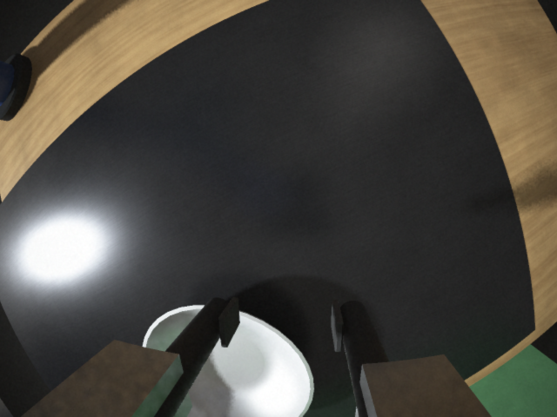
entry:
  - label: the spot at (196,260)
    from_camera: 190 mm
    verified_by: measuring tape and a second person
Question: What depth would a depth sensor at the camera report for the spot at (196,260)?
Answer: That's 190 mm.

